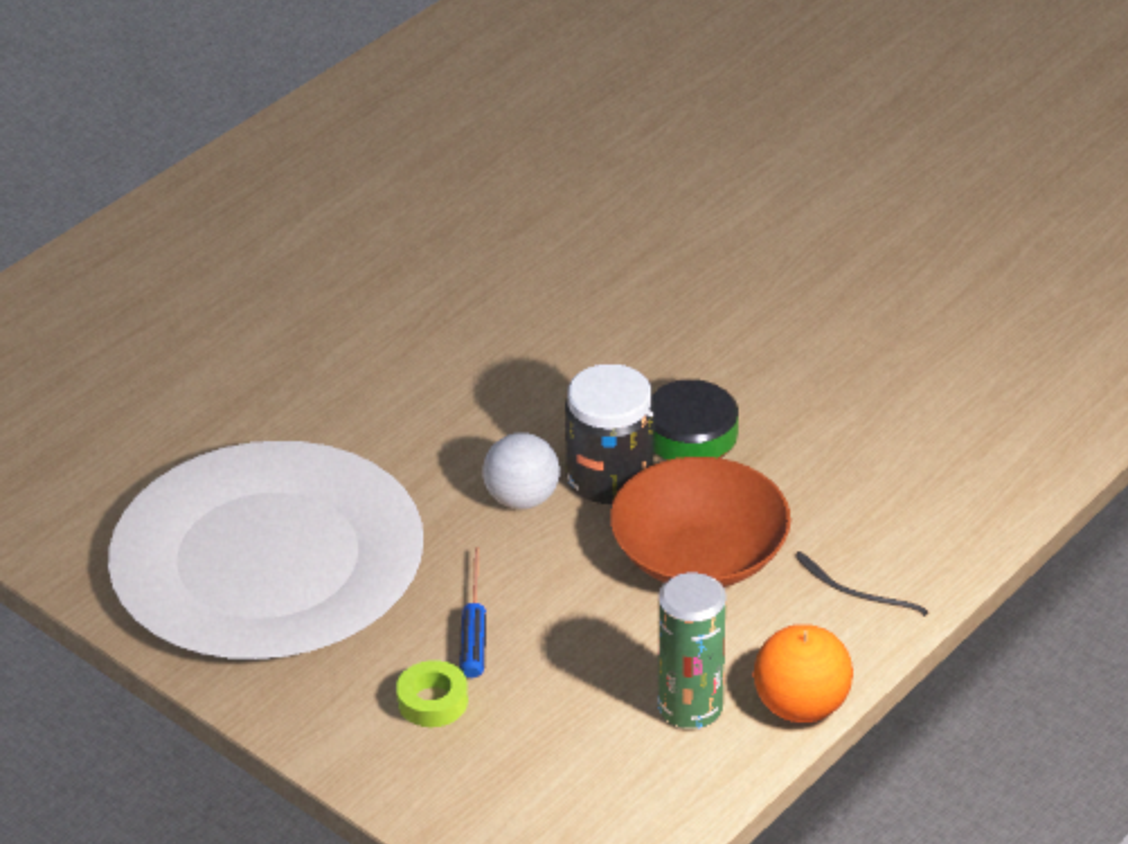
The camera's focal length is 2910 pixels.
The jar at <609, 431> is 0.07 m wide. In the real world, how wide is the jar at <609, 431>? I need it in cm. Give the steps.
Physical size = 7.0 cm, as given
There's nothing to calculate: the width is 7.0 cm.
